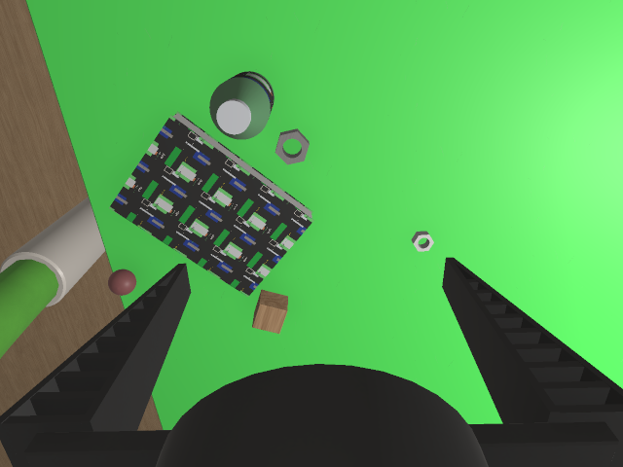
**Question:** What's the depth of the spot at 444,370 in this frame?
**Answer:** Depth: 729 millimetres.

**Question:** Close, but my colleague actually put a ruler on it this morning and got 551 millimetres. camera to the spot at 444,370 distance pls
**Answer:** No need to estimate: it's 551 millimetres.

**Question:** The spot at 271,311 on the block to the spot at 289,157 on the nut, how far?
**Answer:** It comes to 167 millimetres.

